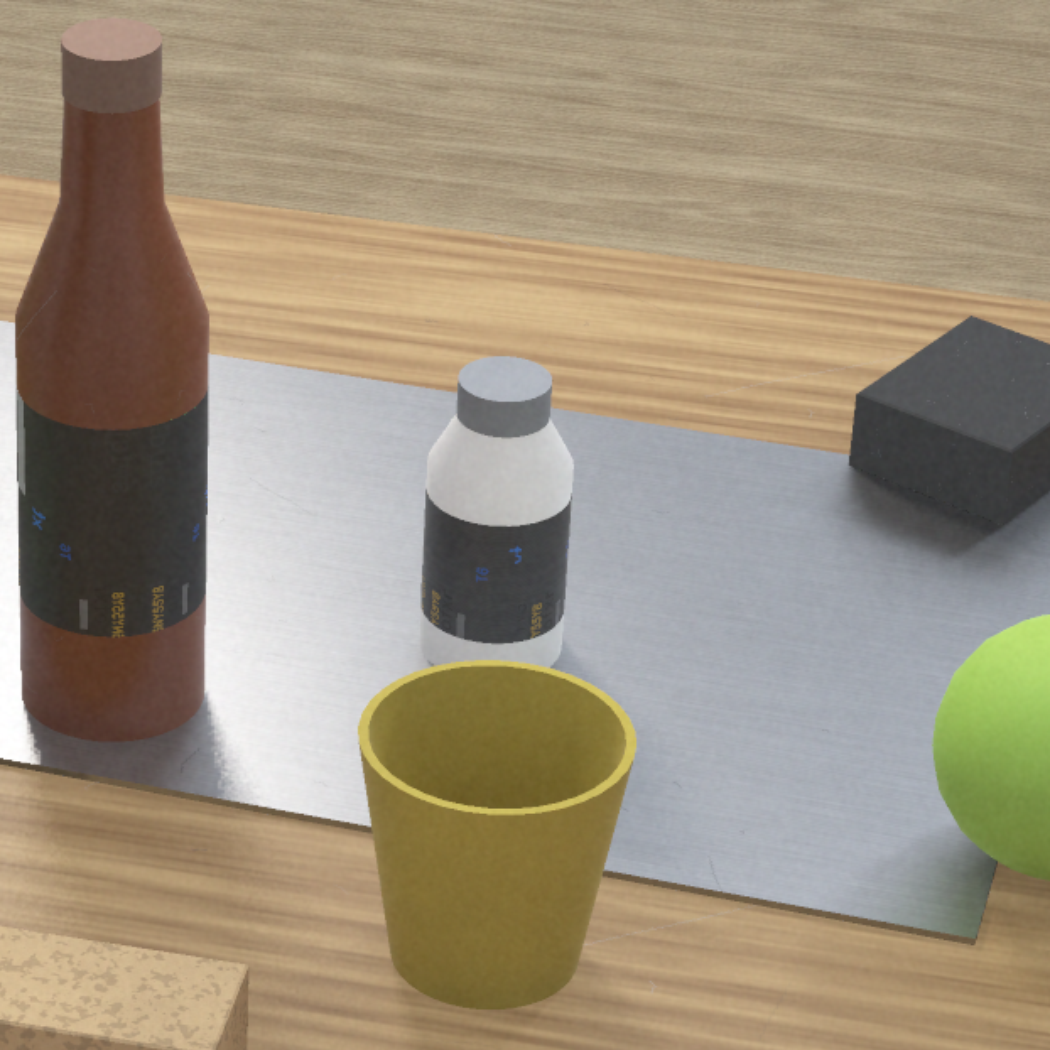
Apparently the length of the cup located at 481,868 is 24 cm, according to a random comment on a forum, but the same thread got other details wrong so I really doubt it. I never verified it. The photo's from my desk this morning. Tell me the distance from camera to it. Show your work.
True span ≈ 10.2 cm
Endpoints: (427, 994), (517, 662)
Span in the image = √((517 − 427)² + (994 − 662)²) = 344 px
Focal length ≈ 4320 px
Distance from the camera = focal length × true span / span in the image = 4320 × 10.2 / 344 = 128.1 cm
